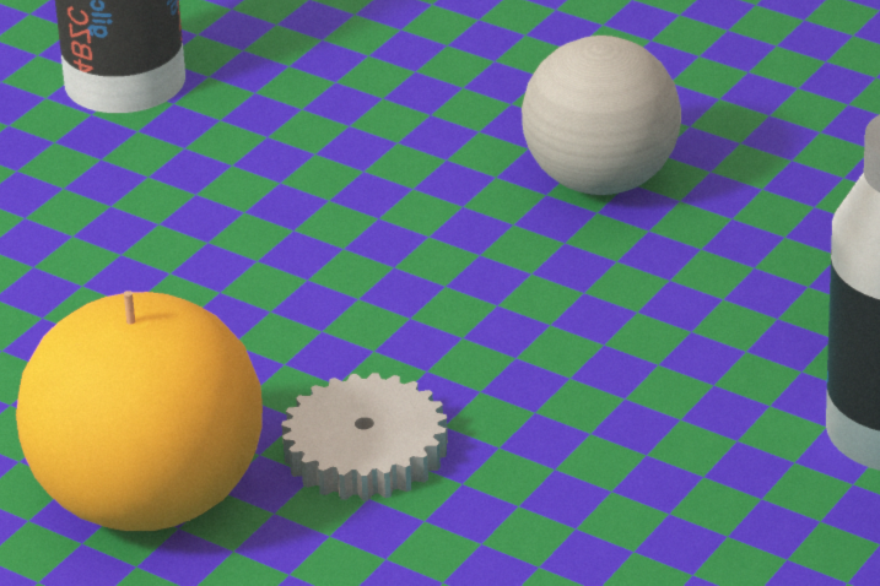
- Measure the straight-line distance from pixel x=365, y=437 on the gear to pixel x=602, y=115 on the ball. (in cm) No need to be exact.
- 15cm
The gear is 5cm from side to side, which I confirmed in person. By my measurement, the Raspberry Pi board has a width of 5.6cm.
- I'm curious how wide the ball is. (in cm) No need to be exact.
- 5cm
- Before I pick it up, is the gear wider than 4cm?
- Yes
